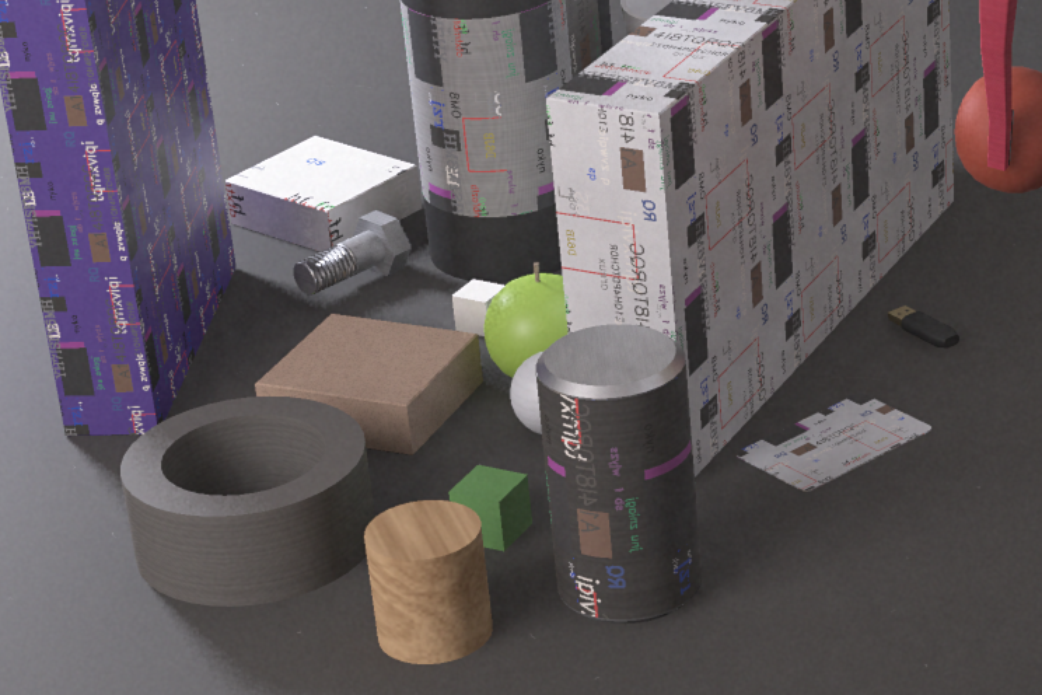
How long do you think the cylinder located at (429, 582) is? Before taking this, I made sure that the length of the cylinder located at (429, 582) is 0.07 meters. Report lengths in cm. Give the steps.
Physical span = 7.0 cm (given)
No estimate is needed, so the answer is 7.0 cm.
